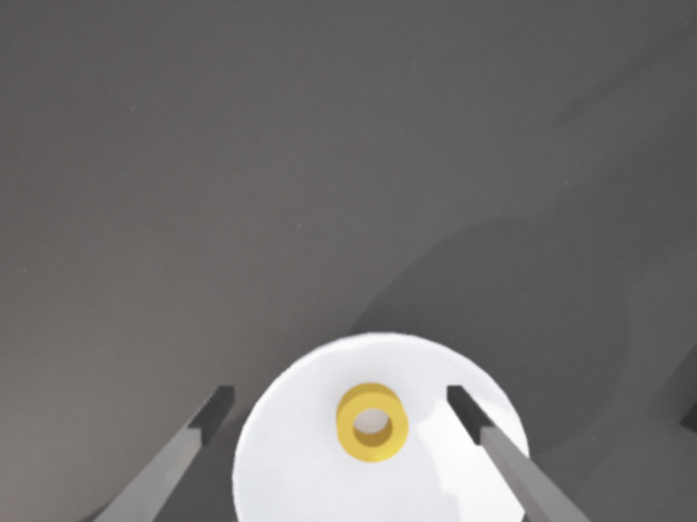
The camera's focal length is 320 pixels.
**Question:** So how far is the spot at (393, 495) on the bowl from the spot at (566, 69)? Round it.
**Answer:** 38 cm

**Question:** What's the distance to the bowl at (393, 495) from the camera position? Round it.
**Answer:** 27 cm

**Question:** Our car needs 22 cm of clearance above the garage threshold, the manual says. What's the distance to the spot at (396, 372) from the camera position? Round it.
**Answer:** 27 cm

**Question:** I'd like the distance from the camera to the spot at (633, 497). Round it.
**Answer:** 106 cm

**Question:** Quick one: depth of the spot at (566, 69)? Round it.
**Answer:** 27 cm

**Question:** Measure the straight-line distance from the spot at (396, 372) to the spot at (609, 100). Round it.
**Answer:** 28 cm

